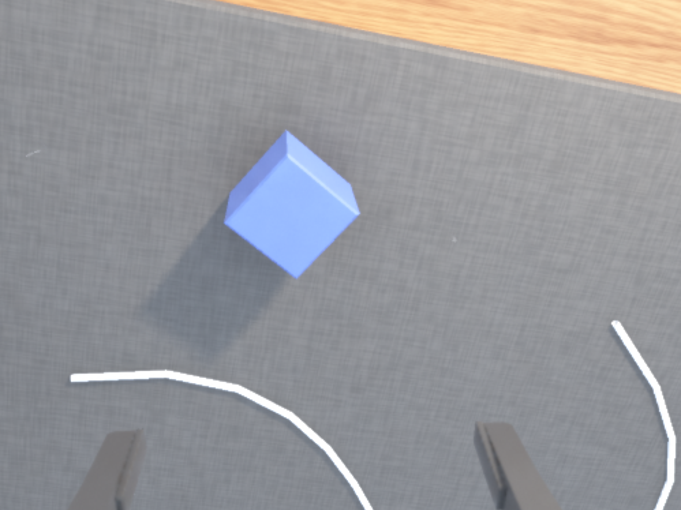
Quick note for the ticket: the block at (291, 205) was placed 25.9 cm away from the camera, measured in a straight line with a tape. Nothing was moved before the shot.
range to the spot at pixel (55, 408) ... 33.6 cm
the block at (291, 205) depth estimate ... 25.9 cm
